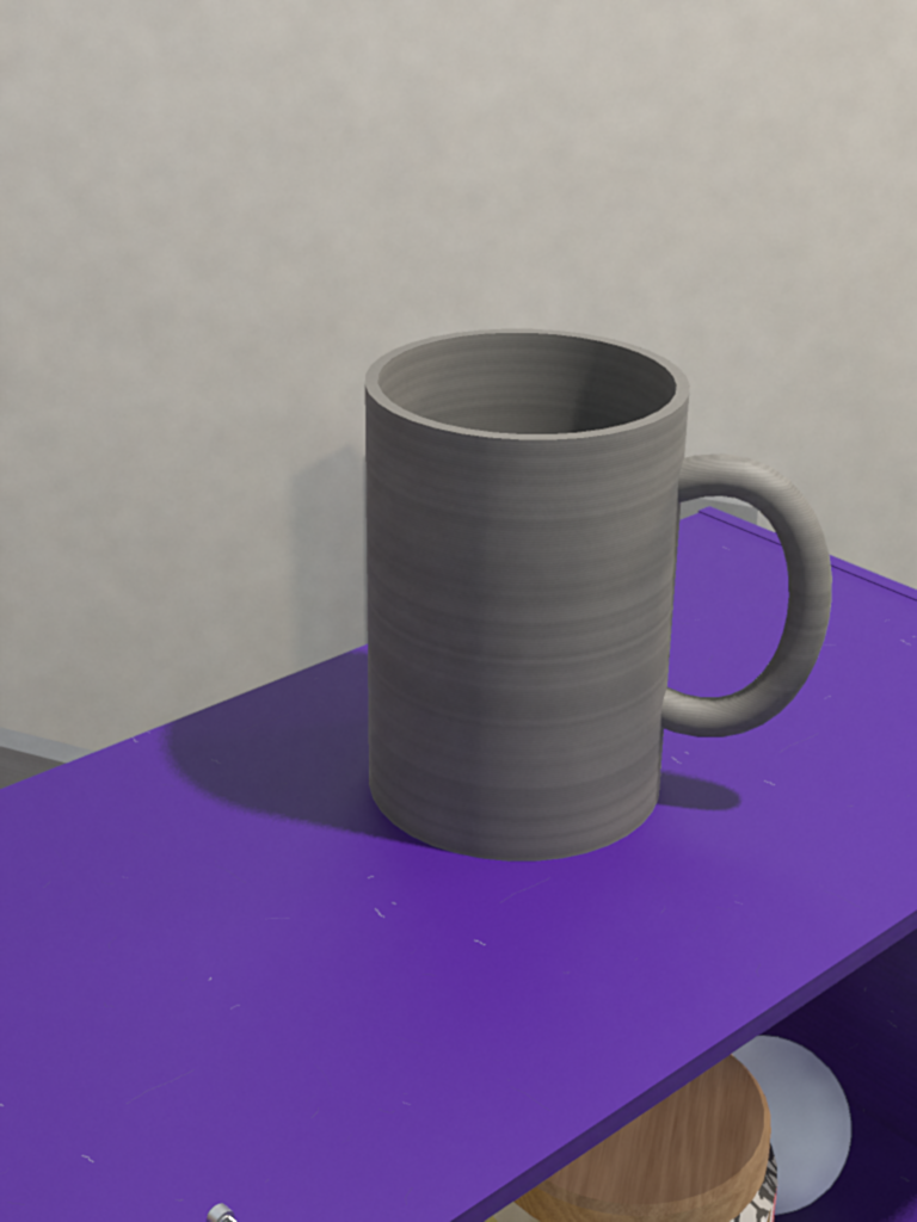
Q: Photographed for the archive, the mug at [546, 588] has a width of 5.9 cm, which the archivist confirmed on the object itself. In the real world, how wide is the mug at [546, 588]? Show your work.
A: True size ~ 5.9 cm (given)
So the width is 5.9 cm.
